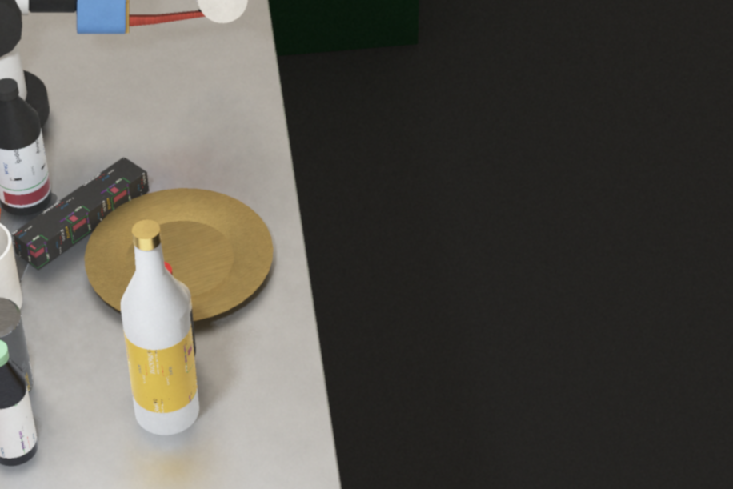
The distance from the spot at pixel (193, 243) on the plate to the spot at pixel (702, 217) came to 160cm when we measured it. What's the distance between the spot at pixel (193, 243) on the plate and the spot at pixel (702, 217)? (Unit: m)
1.6
